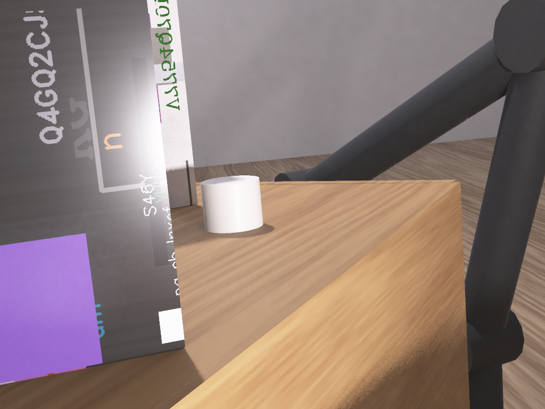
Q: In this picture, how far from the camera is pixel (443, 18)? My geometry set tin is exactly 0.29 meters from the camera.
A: 3.224 meters.
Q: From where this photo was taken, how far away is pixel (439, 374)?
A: 0.419 meters.
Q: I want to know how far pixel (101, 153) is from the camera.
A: 0.209 meters.
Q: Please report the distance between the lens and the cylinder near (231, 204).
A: 0.372 meters.
